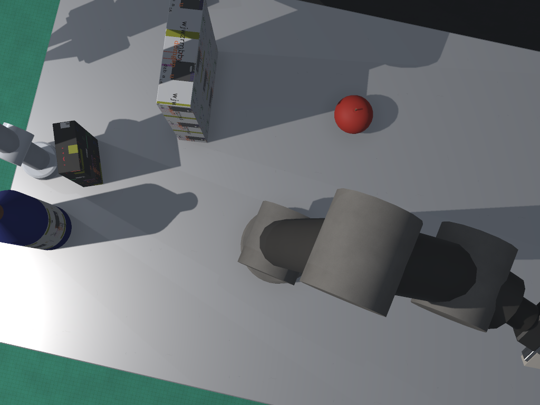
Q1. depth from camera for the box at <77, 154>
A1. Approximately 1335mm.

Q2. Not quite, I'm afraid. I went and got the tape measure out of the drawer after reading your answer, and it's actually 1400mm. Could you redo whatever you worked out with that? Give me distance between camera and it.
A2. 1400mm.

